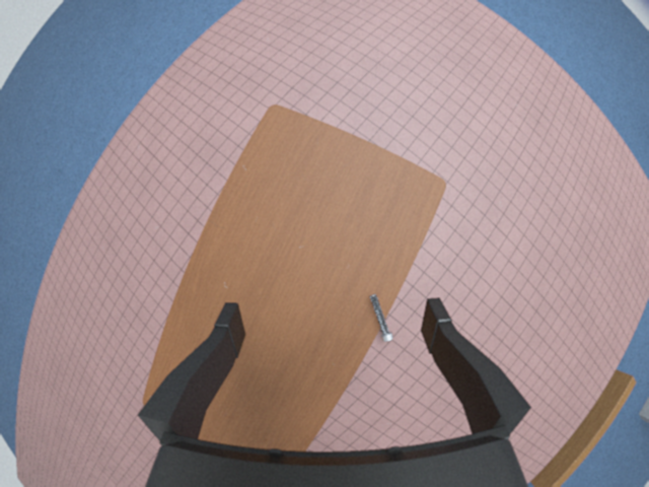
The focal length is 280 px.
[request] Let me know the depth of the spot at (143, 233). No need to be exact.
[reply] 31 centimetres.
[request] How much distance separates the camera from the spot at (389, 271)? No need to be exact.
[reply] 29 centimetres.
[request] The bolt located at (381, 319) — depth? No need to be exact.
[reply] 28 centimetres.
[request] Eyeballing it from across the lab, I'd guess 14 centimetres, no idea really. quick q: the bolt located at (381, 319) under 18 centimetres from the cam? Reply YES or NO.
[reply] NO.
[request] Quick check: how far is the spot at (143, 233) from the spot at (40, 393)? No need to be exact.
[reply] 49 centimetres.
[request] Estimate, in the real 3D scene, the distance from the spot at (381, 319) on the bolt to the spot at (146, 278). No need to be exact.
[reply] 28 centimetres.
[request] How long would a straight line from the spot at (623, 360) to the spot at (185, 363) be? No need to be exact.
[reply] 222 centimetres.
